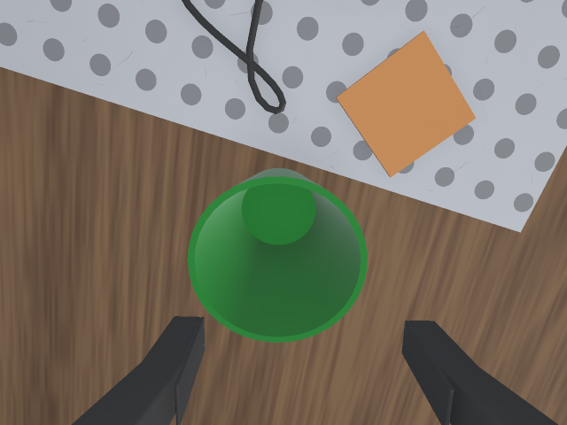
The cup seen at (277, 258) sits 0.24 meters from the camera.
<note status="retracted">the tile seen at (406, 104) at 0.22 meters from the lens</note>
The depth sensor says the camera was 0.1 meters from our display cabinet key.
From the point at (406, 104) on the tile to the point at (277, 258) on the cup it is 0.12 meters.
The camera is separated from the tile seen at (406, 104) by 0.23 meters.
